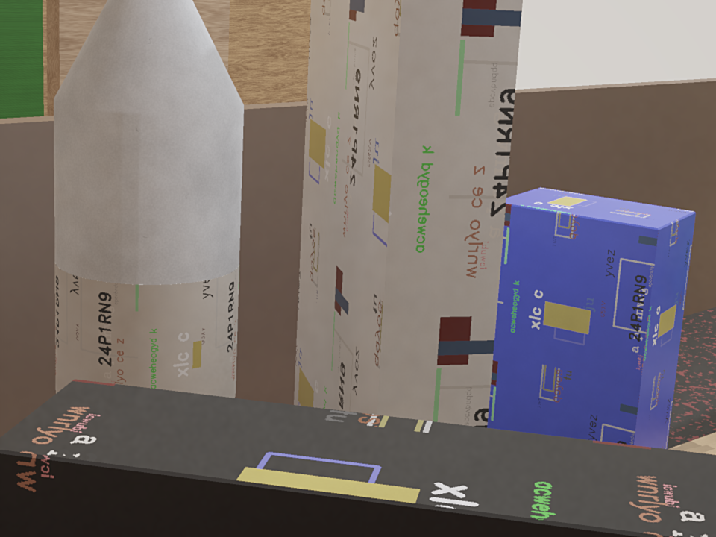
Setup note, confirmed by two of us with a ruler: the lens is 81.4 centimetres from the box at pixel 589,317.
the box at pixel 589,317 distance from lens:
81.4 centimetres
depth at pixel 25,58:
346.1 centimetres
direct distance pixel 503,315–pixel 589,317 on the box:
6.2 centimetres
